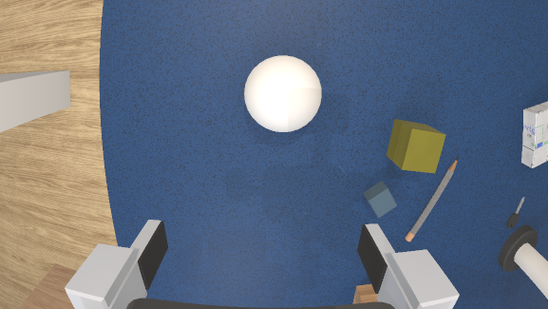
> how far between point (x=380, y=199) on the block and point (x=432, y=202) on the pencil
approximately 0.084 metres
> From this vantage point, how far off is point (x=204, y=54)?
approximately 0.26 metres
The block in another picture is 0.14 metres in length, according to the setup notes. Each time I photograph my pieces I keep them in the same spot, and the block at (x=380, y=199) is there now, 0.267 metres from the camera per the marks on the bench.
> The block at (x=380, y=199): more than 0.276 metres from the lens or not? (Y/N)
N
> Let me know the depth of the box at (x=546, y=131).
approximately 0.241 metres
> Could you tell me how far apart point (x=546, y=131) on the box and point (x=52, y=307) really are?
approximately 1.889 metres
